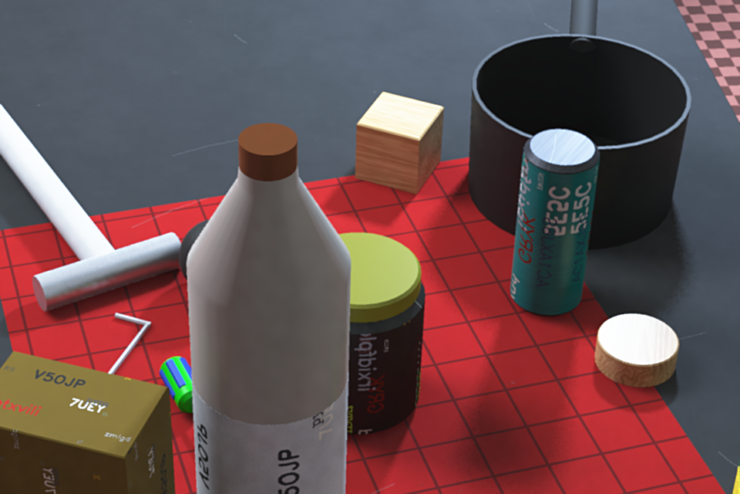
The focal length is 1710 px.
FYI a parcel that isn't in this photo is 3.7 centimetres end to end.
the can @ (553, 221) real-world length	13.9 centimetres
